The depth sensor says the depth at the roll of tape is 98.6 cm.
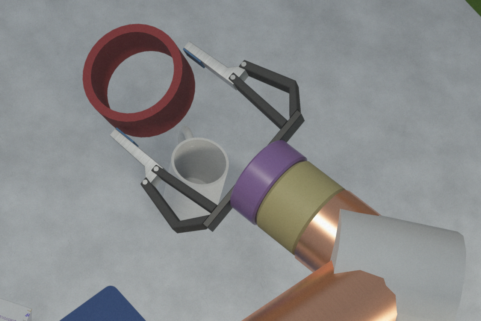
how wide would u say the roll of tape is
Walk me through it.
Distance from the camera ~ 98.6 cm (given)
Endpoints: (100, 114), (178, 47)
Size in pixels = sqrt((178 - 100)**2 + (114 - 47)**2) = 103 px
Focal length ~ 1170 px
Real size = distance from the camera * size in pixels / focal length = 98.6 * 103 / 1170 = 8.7 cm
